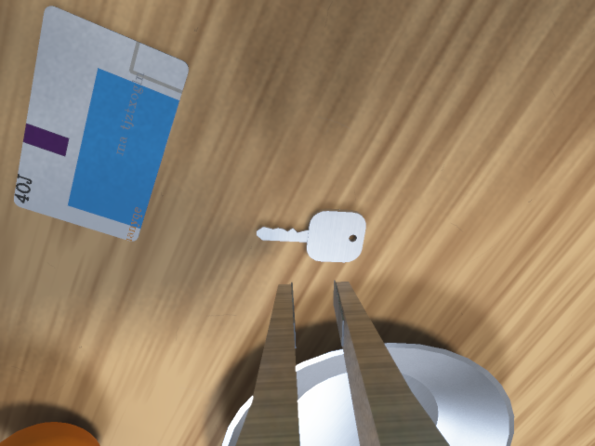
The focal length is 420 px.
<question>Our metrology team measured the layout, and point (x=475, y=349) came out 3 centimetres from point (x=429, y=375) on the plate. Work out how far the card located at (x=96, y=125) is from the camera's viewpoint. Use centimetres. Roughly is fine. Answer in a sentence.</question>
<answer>It's 16 centimetres away.</answer>
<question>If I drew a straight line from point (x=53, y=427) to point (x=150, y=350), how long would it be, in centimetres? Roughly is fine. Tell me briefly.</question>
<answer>6 centimetres</answer>
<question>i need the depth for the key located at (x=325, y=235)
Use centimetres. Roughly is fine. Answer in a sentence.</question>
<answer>It's 19 centimetres away.</answer>
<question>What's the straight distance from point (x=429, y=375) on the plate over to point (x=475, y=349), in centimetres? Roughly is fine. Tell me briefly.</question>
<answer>Using the given value, 3 centimetres.</answer>
